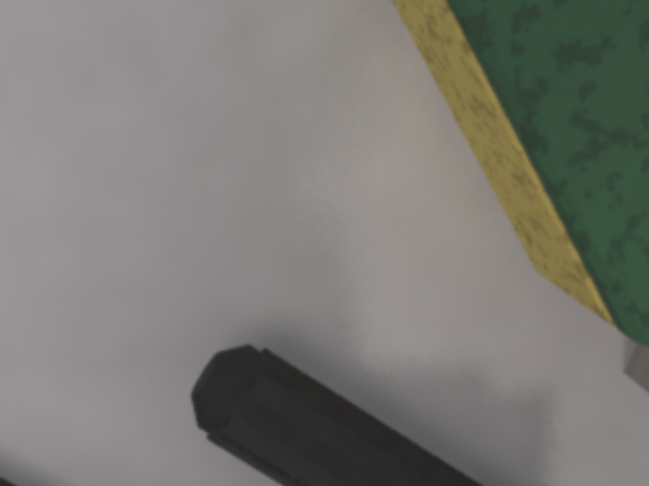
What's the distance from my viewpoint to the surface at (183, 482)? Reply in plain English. Roughly 0.15 metres from the viewpoint.
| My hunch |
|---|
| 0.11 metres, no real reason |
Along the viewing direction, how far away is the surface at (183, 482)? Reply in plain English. 0.15 metres or so.
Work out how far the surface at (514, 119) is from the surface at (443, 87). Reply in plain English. About 0.03 metres apart.
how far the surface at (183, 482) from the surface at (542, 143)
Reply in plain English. That's roughly 0.07 metres.
